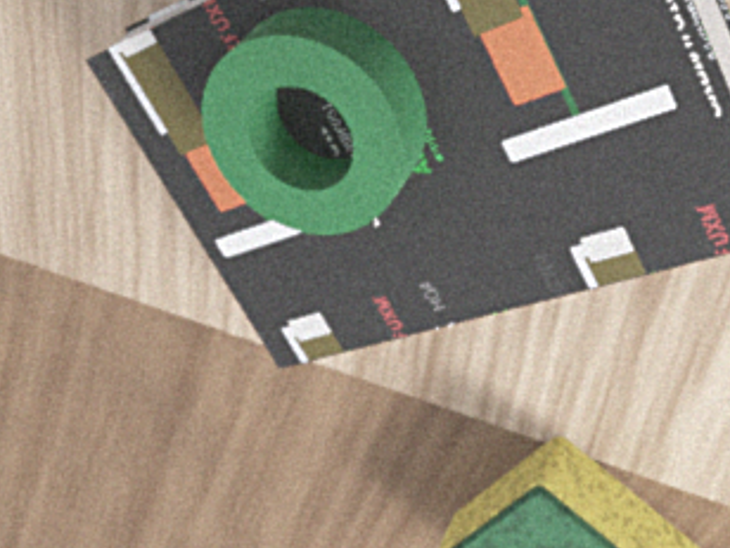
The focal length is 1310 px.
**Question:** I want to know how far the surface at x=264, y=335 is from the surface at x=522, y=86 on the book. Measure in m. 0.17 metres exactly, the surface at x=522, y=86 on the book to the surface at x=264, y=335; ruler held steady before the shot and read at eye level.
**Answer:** 0.17 m.

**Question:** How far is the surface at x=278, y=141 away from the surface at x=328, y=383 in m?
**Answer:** 0.153 m.

